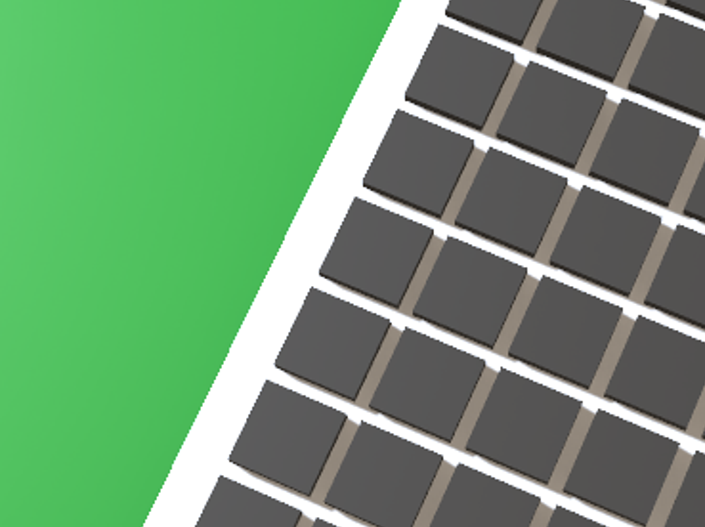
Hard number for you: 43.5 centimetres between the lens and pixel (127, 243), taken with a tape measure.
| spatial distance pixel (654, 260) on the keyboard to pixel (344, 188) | 6.8 centimetres |
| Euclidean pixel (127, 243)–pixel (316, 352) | 5.7 centimetres |
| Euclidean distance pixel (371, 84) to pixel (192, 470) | 9.2 centimetres |
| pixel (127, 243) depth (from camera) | 43.5 centimetres |
